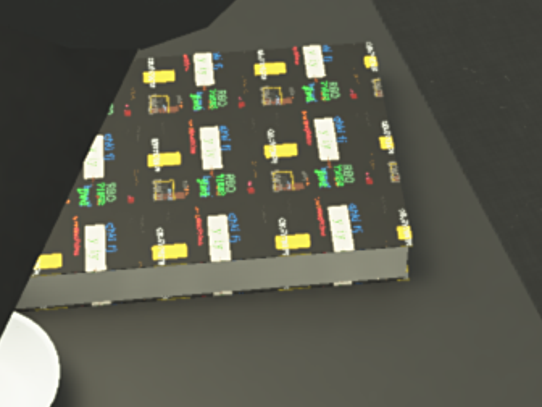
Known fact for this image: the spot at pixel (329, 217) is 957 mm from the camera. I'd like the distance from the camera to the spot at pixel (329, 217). 957 mm
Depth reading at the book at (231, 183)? 976 mm
